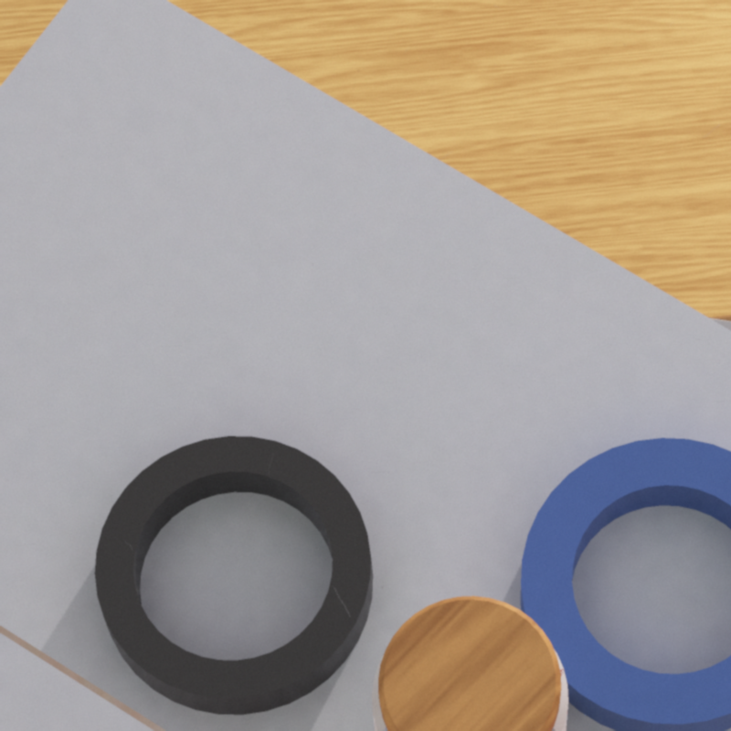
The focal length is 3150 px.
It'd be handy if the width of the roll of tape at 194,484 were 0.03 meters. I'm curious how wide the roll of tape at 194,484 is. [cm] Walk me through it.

Distance: about 120.6 cm
Edges: (104, 619), (366, 531)
Apparent size = sqrt((366 - 104)^2 + (619 - 531)^2) = 276 px
Physical size = distance * apparent size / focal length = 120.6 * 276 / 3150 = 10.6 cm
